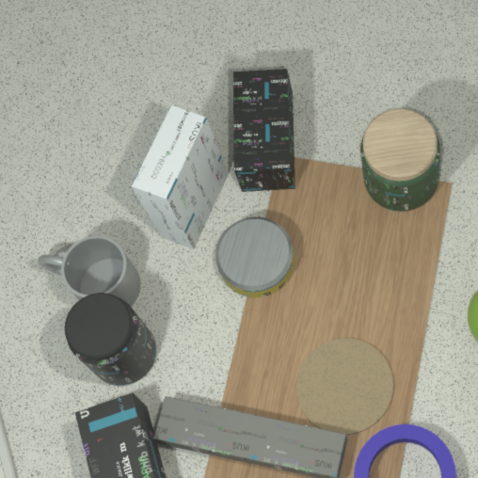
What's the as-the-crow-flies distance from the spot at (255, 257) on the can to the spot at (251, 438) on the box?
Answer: 0.2 meters
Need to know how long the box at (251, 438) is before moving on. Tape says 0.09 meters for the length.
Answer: 0.09 meters
